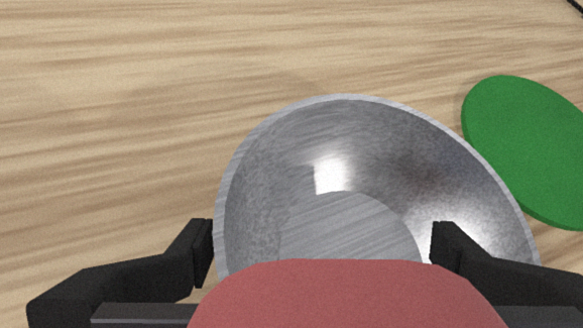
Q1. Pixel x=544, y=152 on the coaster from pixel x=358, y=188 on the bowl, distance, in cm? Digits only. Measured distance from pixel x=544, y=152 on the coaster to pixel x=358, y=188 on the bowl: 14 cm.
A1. 14

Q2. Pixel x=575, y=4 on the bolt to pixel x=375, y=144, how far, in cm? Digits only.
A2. 31.6

